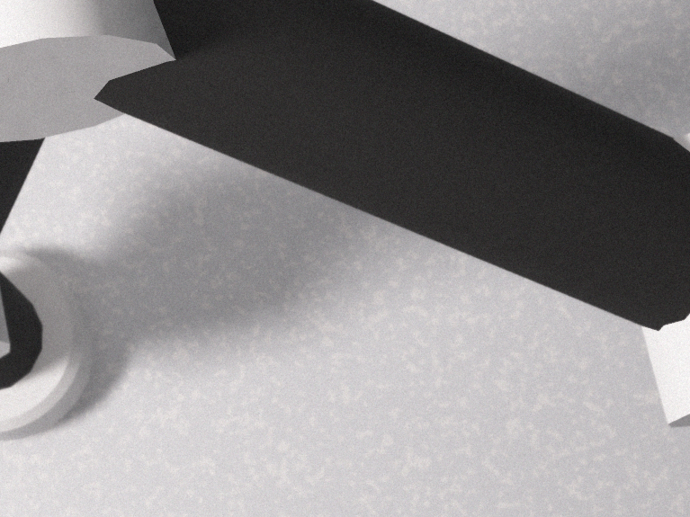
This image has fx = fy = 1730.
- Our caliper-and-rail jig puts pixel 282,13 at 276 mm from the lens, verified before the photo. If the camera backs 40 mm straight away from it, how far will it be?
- It works out to 316 mm.
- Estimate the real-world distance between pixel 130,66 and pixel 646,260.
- 96 mm
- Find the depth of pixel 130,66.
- The camera is 270 mm from pixel 130,66.
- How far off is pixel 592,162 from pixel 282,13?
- It comes to 60 mm.
